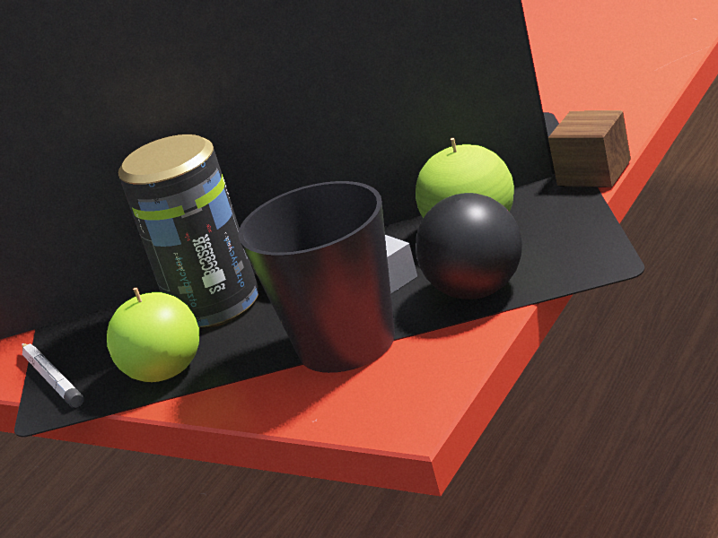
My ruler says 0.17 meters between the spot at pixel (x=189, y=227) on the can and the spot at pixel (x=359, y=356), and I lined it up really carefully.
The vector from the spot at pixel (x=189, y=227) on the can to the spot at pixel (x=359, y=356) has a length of 0.17 meters.
